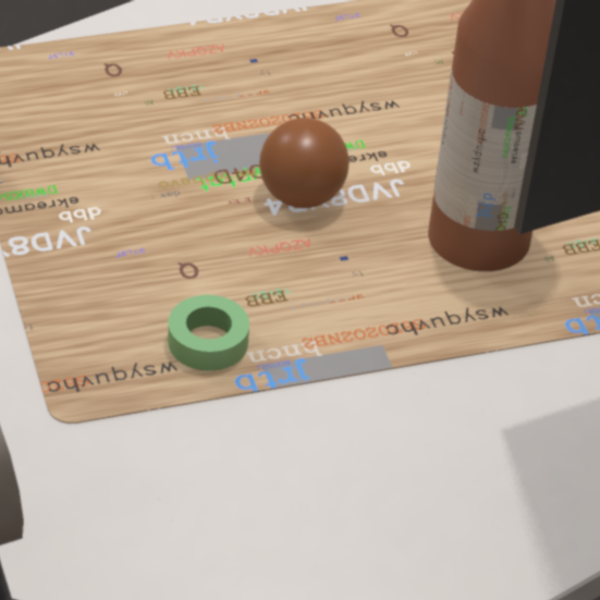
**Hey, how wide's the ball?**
0.07 meters

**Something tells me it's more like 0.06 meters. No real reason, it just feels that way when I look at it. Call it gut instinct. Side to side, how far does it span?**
0.07 meters

